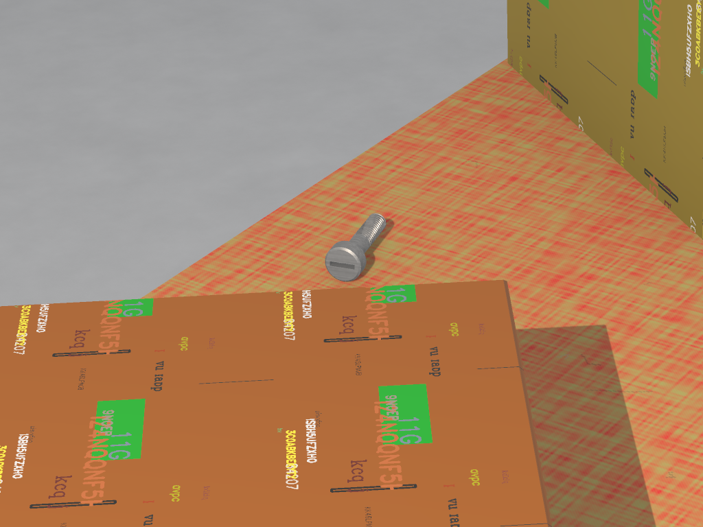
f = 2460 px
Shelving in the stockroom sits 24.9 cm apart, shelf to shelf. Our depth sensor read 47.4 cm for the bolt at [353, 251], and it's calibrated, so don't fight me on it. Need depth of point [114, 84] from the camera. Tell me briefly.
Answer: It's 175.9 cm away.
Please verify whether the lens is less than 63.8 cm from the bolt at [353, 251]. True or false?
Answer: true
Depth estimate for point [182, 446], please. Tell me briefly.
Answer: It's 33.9 cm away.
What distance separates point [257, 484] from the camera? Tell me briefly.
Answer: 33 cm from the camera.
